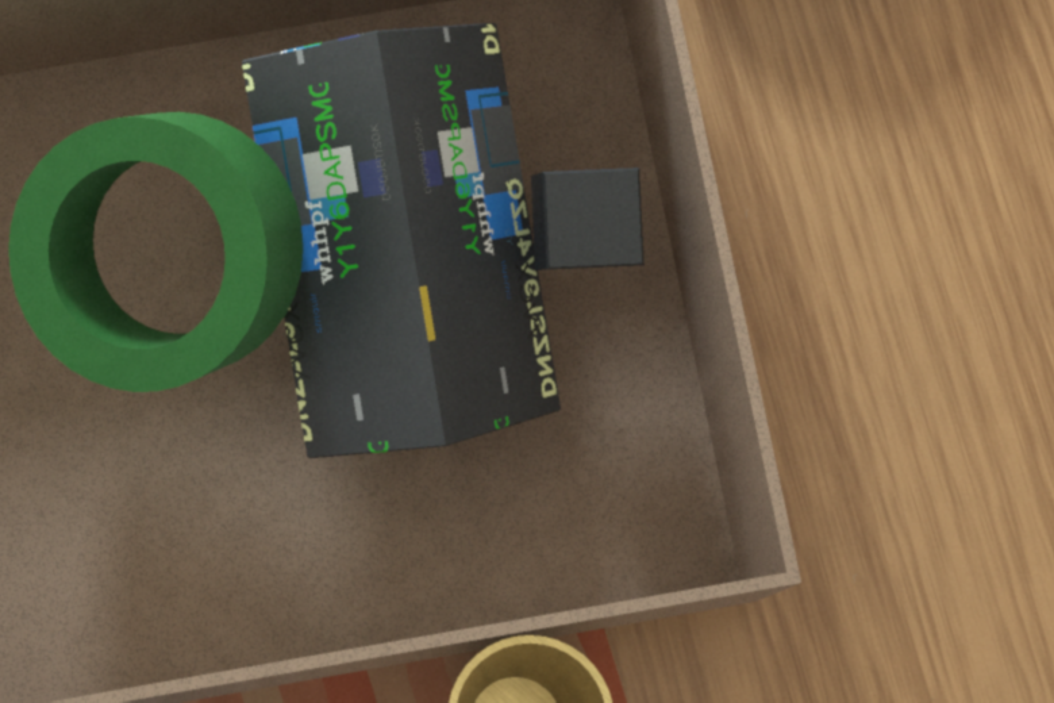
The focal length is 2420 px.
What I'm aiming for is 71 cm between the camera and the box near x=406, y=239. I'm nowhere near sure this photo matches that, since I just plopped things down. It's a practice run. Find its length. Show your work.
Depth ~ 97.3 cm
Opposite edges: (367, 33), (436, 446)
Apparent span = sqrt((436 - 367)**2 + (446 - 33)**2) = 419 px
Real span = depth * apparent span / focal length = 97.3 * 419 / 2420 = 16.8 cm
